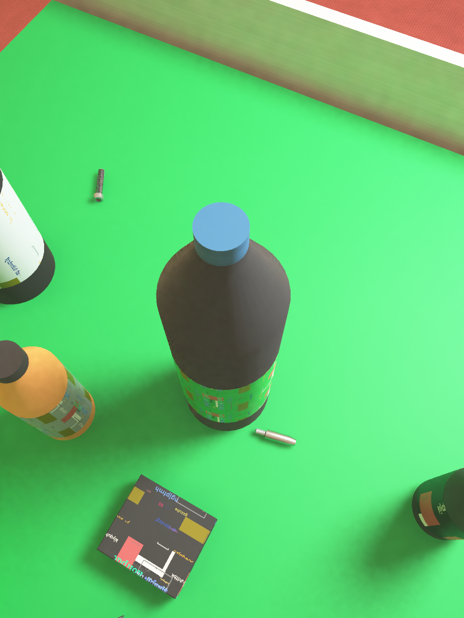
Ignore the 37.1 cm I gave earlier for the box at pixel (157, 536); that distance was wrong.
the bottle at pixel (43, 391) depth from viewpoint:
42.6 cm.
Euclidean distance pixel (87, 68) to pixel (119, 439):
52.6 cm.
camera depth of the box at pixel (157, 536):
47.6 cm.
